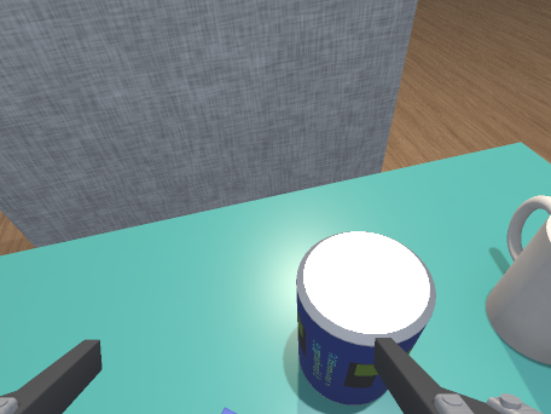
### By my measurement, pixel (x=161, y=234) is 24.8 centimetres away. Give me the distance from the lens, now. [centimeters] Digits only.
24.8

